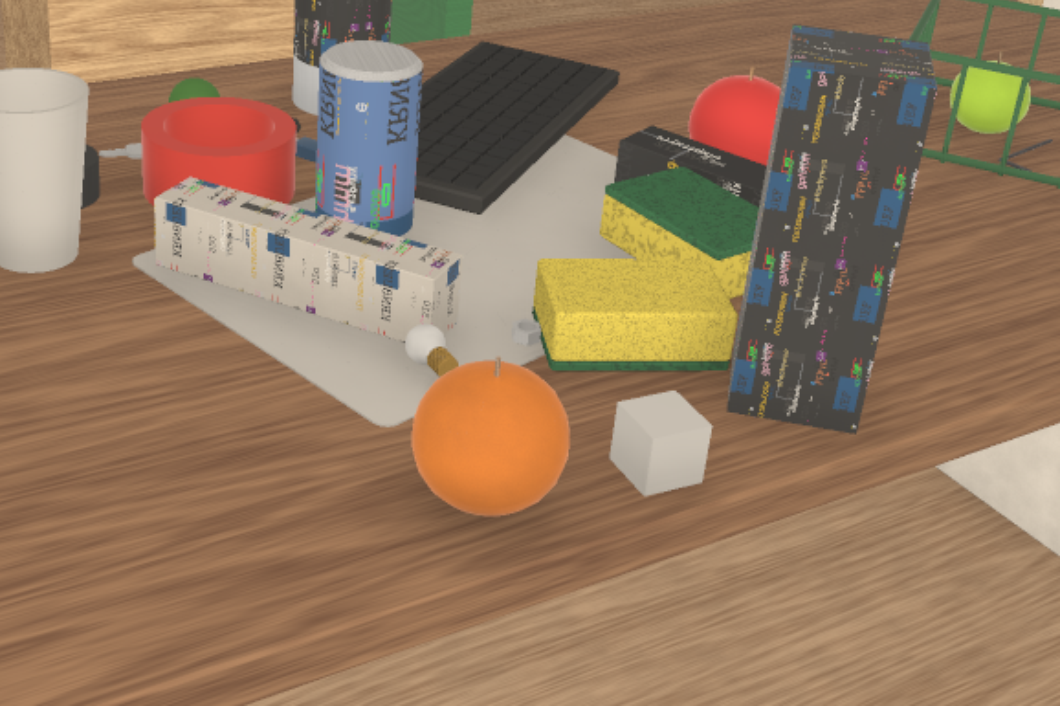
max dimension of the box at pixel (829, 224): 8.5 inches
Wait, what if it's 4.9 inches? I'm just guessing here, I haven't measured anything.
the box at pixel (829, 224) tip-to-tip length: 8.5 inches
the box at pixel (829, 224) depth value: 31 inches
